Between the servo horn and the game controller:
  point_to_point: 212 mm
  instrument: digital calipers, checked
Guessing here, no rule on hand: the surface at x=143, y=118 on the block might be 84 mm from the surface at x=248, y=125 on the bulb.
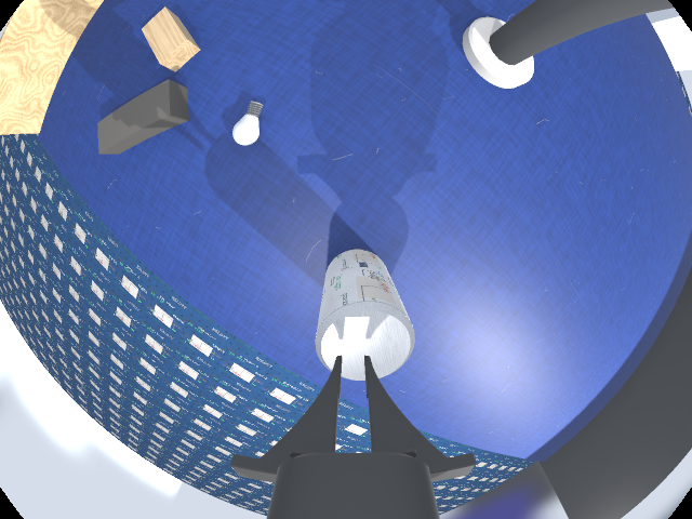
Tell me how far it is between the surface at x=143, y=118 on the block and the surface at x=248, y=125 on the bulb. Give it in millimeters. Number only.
124
